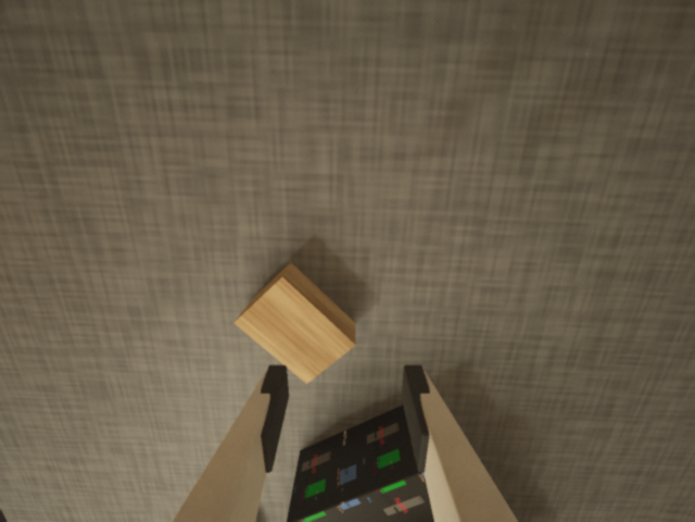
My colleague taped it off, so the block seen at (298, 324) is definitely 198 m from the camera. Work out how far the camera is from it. About 198 mm, going by the photo. Is 198 m a typo?
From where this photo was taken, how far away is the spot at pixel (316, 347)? 204 mm or so.
